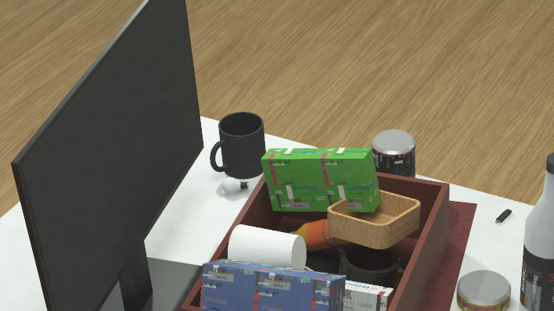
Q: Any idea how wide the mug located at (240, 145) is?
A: Approx. 0.09 m.
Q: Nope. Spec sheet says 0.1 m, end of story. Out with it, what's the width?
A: 0.1 m.
